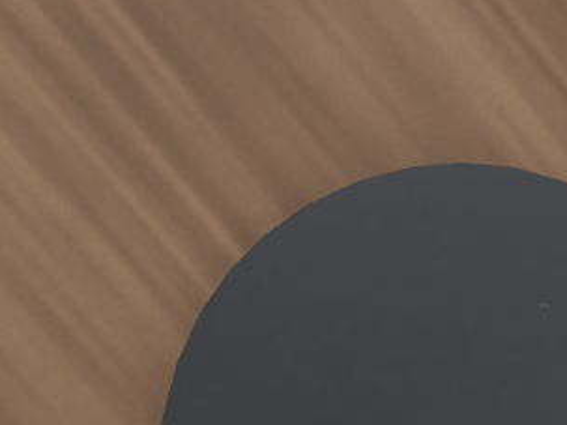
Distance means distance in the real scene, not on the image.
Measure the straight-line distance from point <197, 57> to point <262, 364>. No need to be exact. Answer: The distance is about 5cm.
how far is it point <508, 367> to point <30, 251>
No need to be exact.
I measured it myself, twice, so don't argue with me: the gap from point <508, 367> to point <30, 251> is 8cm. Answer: The stated value is 8cm.
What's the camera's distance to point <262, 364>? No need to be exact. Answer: The depth is 19cm.
